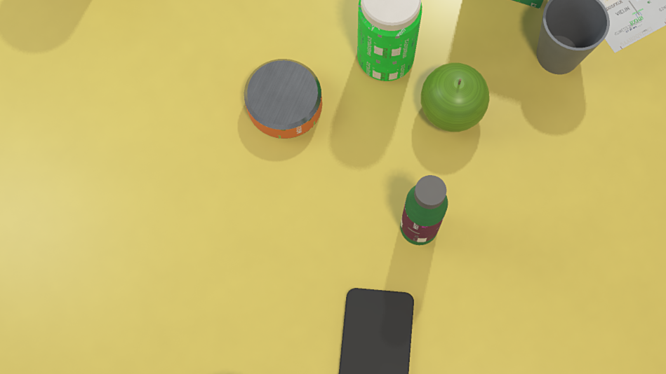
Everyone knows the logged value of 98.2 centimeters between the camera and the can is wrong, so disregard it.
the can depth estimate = 88.7 centimeters
